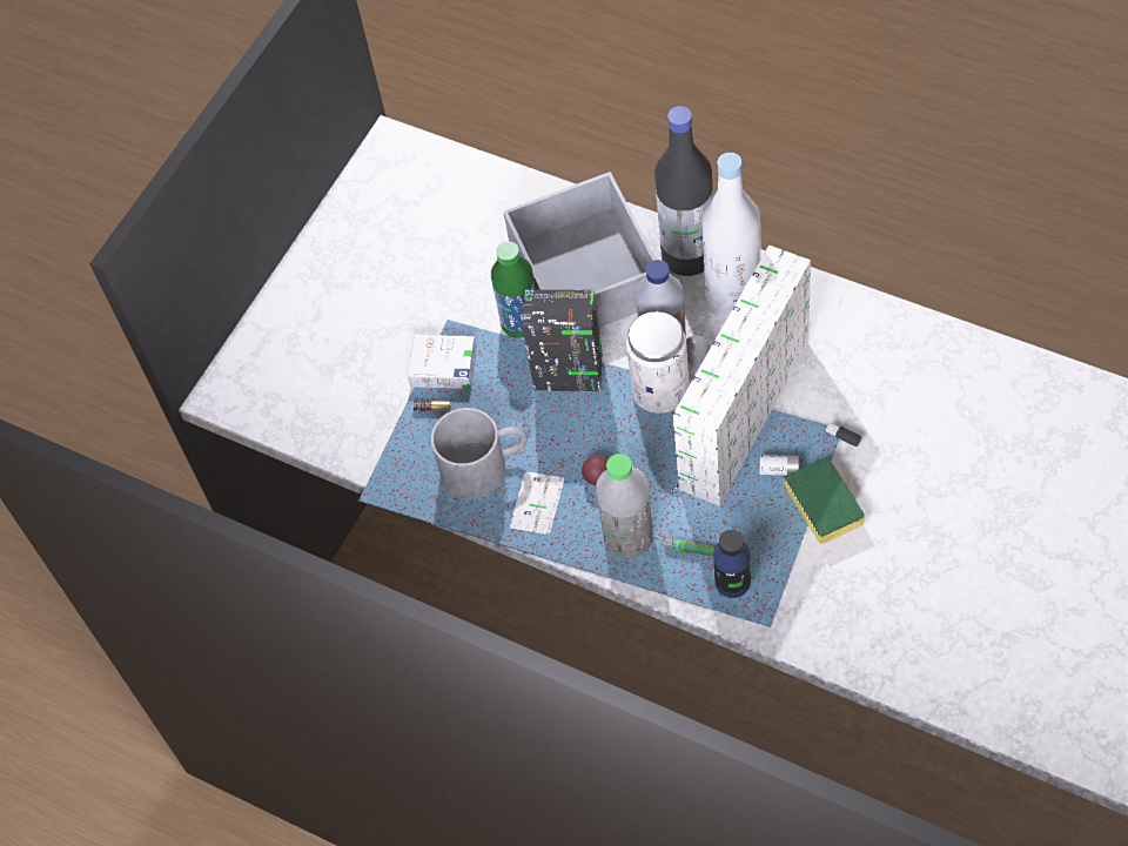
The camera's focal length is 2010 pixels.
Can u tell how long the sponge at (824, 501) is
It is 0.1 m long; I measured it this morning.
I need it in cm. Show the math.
Physical size ≈ 10.0 cm (given)
There's nothing to calculate: the length is 10.0 cm.
